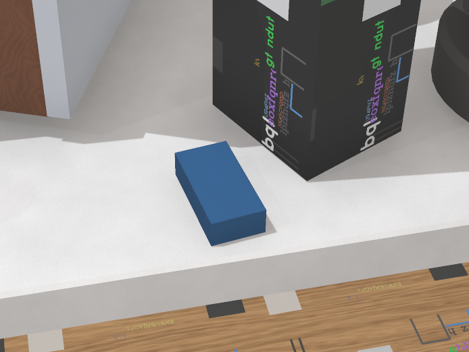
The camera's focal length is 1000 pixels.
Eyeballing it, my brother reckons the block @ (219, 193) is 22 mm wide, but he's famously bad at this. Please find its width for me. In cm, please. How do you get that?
Distance from the camera ≈ 46.5 cm
Endpoints: (192, 206), (248, 178)
Span in pixels = √((248 − 192)² + (206 − 178)²) = 63 px
Real span = distance from the camera × span in pixels / focal length = 46.5 × 63 / 1000 = 2.9 cm
